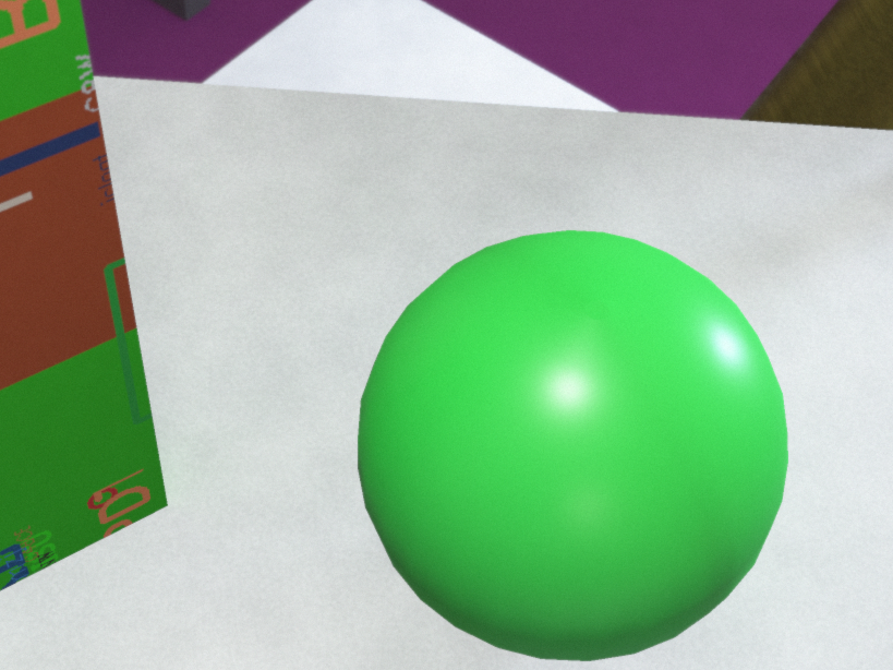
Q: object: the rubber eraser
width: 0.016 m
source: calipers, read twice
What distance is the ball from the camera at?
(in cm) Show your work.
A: True span ~ 6.9 cm
Edge pixels: (358, 445), (787, 445)
Span in pixels = 787 - 358 = 429 px
Focal length ~ 1580 px
Depth = focal length * true span / span in pixels = 1580 * 6.9 / 429 = 25.4 cm
